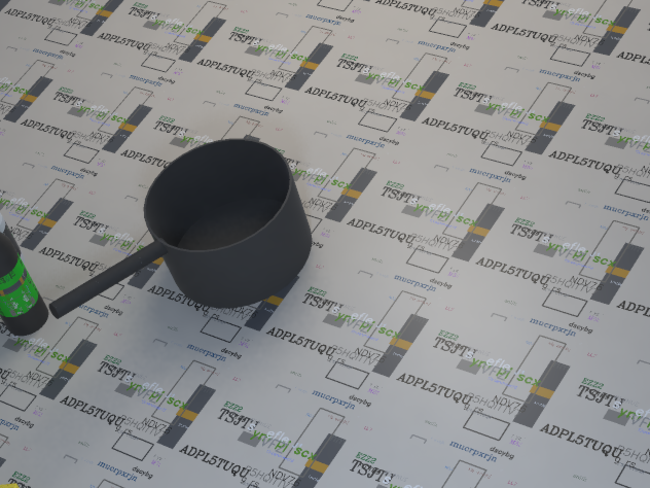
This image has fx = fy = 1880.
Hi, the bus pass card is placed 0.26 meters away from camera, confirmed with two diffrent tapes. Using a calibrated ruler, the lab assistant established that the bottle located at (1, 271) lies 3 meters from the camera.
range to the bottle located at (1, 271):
3 meters.
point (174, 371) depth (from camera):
3 meters.
